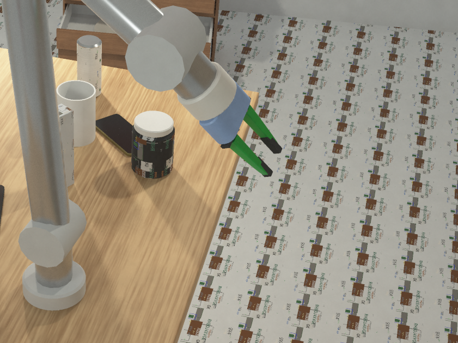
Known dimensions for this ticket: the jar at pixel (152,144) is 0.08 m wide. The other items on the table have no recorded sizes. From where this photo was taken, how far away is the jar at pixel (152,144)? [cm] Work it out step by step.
Actual span = 8.0 cm (from the question)
Edge pixels: (131, 143), (174, 145)
Span in pixels = sqrt((174 - 131)**2 + (145 - 143)**2) = 43 px
Focal length ~ 1080 px
Depth = focal length * actual span / span in pixels = 1080 * 8.0 / 43 = 200.9 cm
